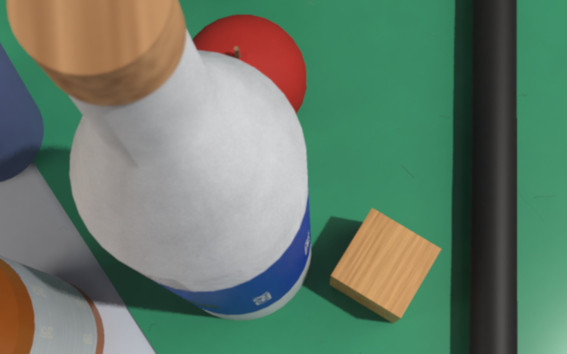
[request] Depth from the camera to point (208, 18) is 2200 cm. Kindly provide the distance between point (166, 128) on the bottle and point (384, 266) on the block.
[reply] 23.2 cm
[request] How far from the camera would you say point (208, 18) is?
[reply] 2200 cm can't be right. It looks like about 47.6 cm.
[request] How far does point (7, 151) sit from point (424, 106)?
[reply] 22.5 cm
